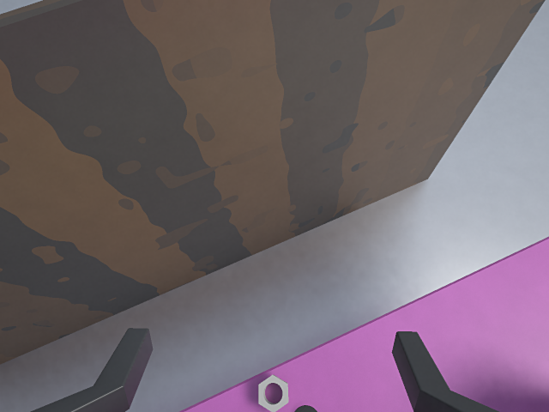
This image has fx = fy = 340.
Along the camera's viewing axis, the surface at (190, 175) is 62.3 cm out.
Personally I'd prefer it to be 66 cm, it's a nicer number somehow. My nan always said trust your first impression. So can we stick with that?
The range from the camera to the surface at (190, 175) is 62.3 cm.
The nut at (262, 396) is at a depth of 30.3 cm.
